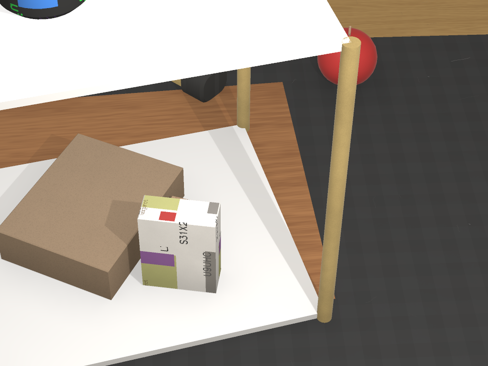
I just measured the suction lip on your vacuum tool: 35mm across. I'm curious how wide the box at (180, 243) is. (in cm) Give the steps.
Depth ~ 88.5 cm
Opposite edges: (139, 239), (220, 248)
Apparent span = sqrt((220 - 139)**2 + (248 - 239)**2) = 81 px
Focal length ~ 1090 px
Actual span = depth * apparent span / focal length = 88.5 * 81 / 1090 = 6.6 cm
